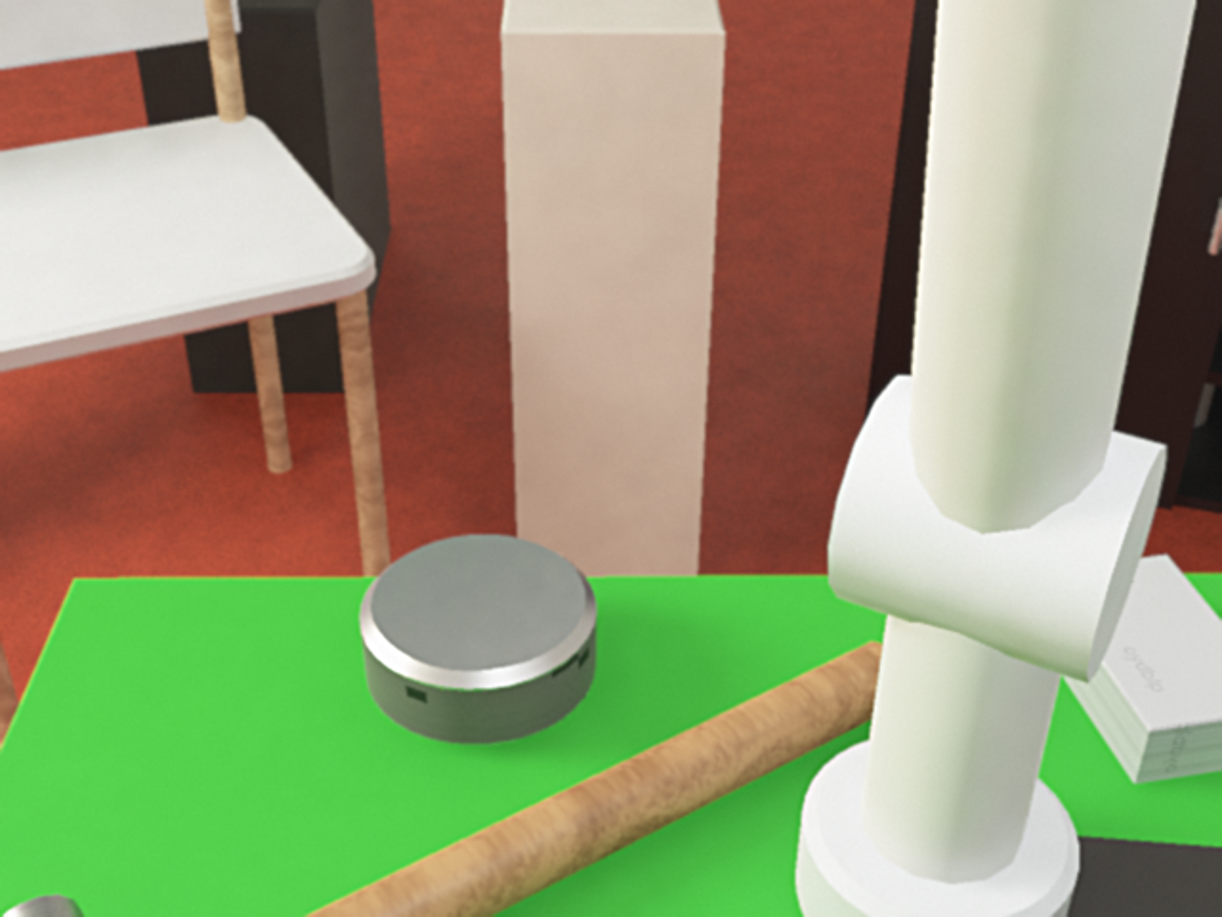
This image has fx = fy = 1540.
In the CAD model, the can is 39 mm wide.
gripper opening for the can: 39 mm
